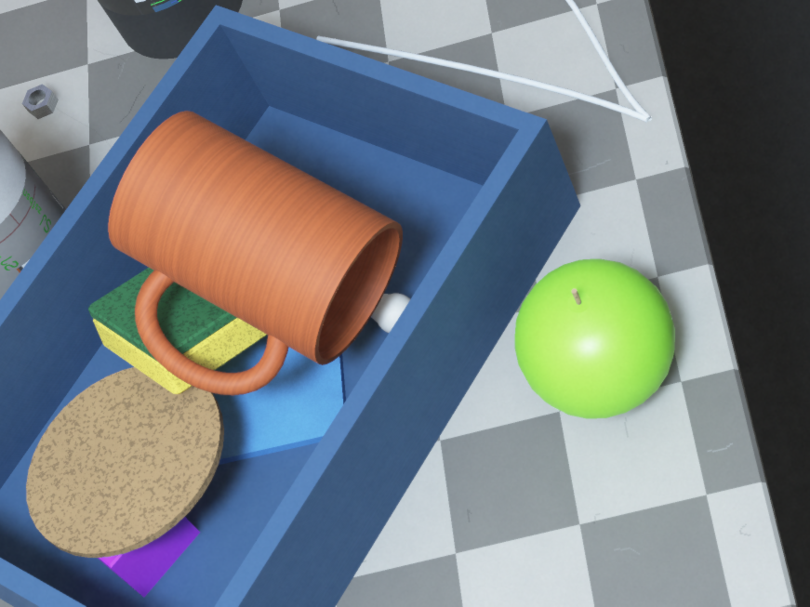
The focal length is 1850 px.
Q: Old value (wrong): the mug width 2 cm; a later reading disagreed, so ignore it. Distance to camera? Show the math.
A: Actual span: about 12.6 cm
Opposite edges: (112, 205), (355, 337)
Apparent span = sqrt((355 - 112)^2 + (337 - 205)^2) = 277 px
Distance from the camera = focal length * actual span / apparent span = 1850 * 12.6 / 277 = 84.2 cm
